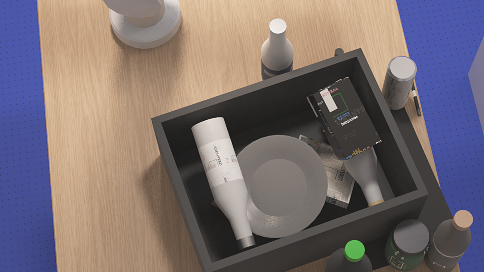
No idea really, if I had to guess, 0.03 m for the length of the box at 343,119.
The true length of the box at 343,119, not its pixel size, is 0.13 m.
